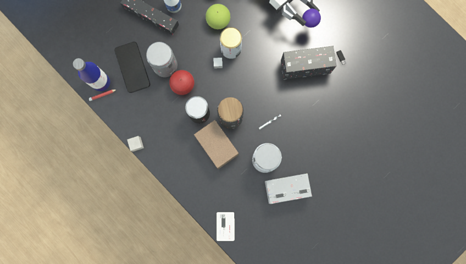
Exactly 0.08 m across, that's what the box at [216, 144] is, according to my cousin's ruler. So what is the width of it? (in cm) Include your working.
True span = 8.0 cm (your figure)
There's nothing to calculate: the width is 8.0 cm.
